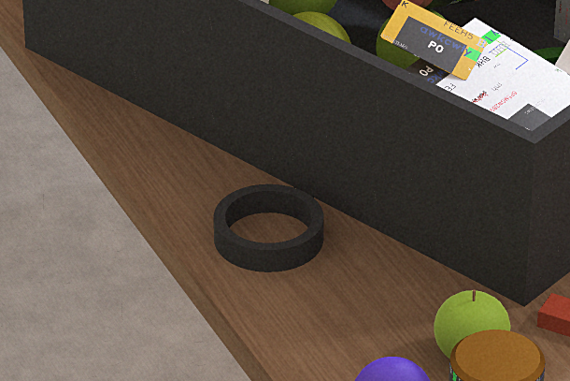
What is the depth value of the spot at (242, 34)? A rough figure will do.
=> 2.6 m
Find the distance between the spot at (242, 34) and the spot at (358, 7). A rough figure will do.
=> 0.3 m
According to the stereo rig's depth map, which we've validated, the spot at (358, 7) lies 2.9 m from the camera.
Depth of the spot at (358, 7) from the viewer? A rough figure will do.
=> 2.9 m
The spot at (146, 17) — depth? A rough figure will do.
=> 2.7 m
